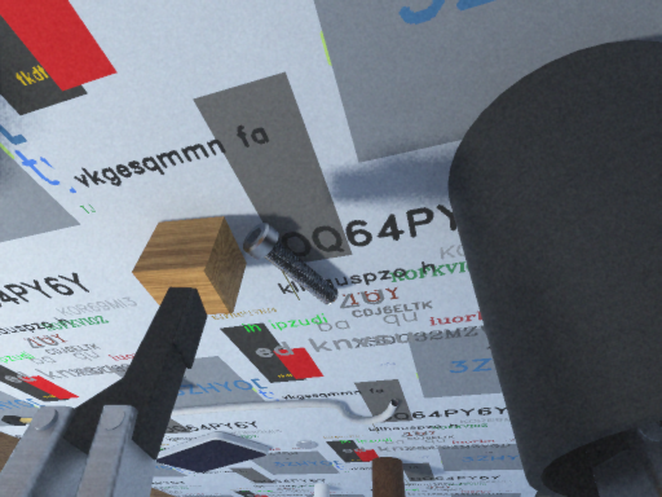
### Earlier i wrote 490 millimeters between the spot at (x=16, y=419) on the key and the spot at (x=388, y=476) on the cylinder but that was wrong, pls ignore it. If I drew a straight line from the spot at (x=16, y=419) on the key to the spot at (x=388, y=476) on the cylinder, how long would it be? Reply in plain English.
Roughly 384 millimeters.

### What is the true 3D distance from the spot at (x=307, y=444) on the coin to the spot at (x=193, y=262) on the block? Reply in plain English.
The distance is about 318 millimeters.

